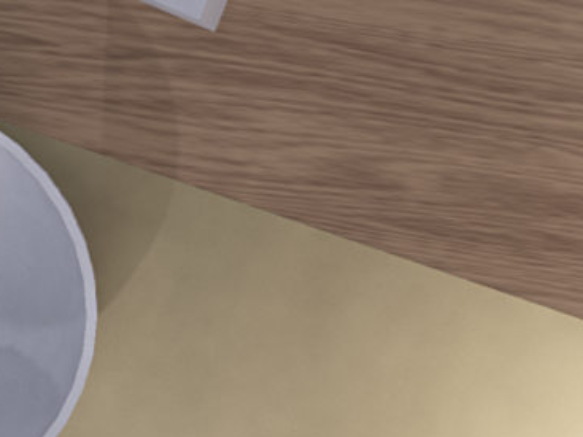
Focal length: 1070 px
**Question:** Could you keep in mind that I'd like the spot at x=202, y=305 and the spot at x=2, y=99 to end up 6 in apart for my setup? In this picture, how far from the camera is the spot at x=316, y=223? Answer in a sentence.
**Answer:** Along the camera's viewing axis, the spot at x=316, y=223 is 14.7 in out.

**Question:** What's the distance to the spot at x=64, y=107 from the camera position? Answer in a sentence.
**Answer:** In camera coordinates, the spot at x=64, y=107 has a depth of 14.6 in.

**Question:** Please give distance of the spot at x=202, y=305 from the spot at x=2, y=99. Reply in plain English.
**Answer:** Straight-line distance, the spot at x=202, y=305 to the spot at x=2, y=99: 3.9 in.

